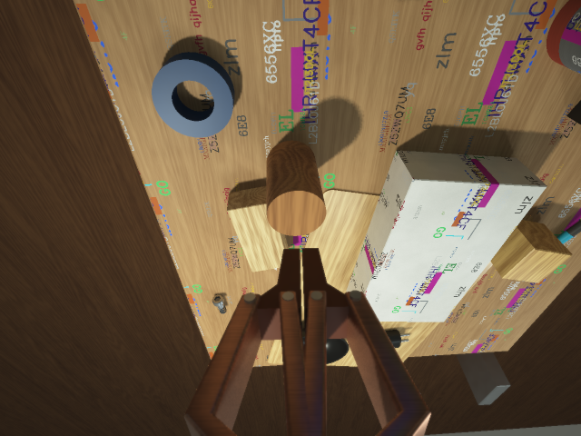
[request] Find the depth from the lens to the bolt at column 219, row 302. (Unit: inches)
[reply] I'd estimate 17.3in.
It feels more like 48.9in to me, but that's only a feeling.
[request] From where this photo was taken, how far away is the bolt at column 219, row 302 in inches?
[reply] That's 17.3in.
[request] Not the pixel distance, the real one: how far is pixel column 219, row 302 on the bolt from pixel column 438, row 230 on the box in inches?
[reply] roughly 11.4in
